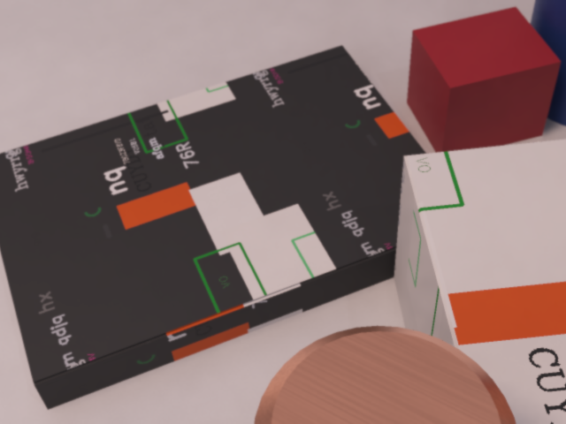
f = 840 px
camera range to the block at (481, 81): 36.4 centimeters
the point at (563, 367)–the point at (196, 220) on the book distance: 16.8 centimeters
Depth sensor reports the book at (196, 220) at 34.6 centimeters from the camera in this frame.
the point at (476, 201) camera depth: 27.4 centimeters
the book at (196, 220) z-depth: 34.6 centimeters
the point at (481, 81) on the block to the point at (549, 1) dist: 4.9 centimeters
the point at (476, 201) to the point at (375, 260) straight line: 6.7 centimeters
